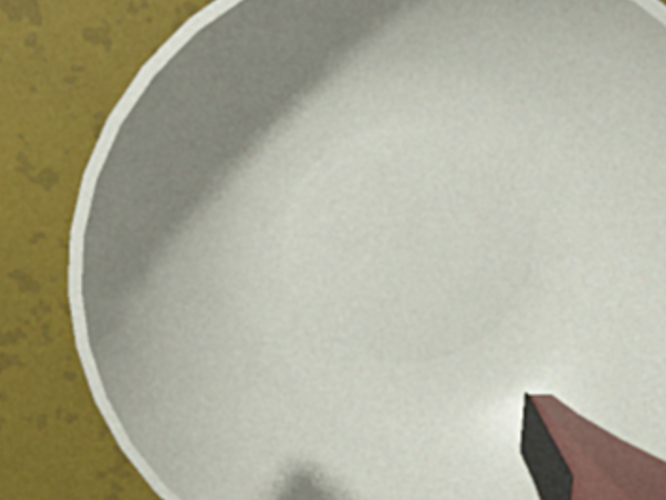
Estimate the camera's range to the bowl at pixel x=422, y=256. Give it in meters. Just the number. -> 0.23
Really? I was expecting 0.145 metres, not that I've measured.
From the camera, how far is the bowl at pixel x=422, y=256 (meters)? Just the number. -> 0.23
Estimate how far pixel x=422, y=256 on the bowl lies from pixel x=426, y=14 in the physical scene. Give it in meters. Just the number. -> 0.069
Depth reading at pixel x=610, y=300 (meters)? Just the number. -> 0.225
